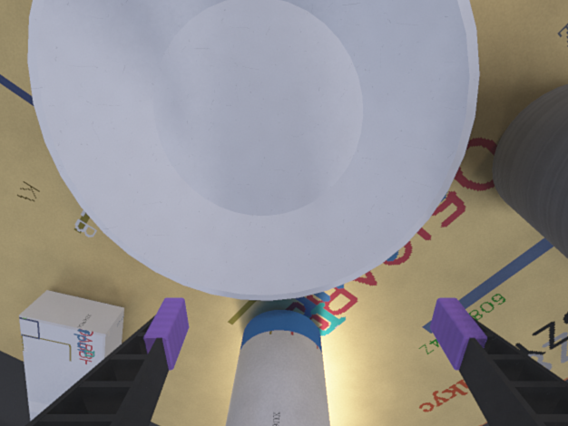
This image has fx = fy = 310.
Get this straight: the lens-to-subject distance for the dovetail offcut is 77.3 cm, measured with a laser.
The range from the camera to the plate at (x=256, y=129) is 12.6 cm.
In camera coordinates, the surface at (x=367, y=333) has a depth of 17.5 cm.
